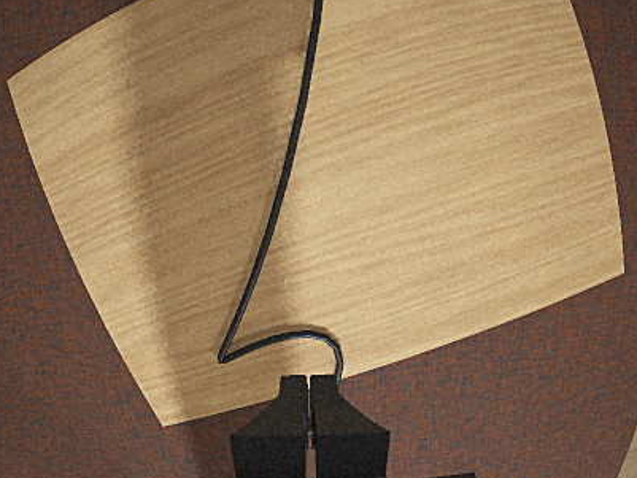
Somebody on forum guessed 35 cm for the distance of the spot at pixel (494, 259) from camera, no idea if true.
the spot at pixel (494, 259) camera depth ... 26.9 cm
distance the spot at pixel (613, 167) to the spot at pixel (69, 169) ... 37.3 cm
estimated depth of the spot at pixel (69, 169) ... 24.9 cm
